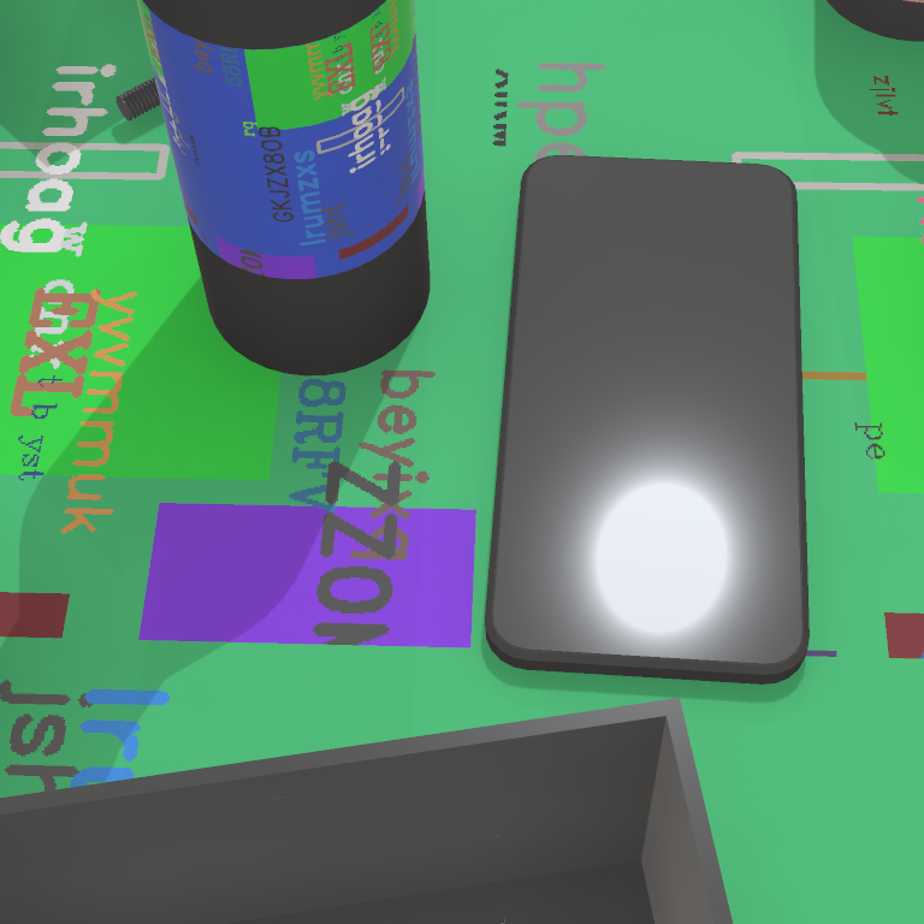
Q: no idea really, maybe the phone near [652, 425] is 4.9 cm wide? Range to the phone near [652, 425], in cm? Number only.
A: 44.1
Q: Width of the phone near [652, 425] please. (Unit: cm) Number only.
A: 7.4
